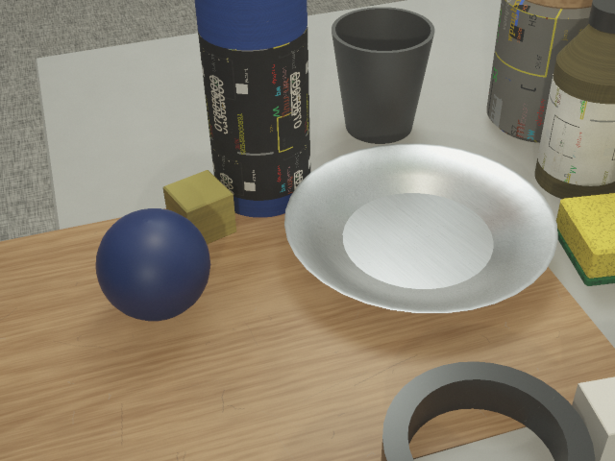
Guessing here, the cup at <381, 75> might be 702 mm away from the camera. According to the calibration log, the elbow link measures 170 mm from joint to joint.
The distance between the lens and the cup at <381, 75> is 596 mm.
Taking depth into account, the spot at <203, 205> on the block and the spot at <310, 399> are 152 mm apart.
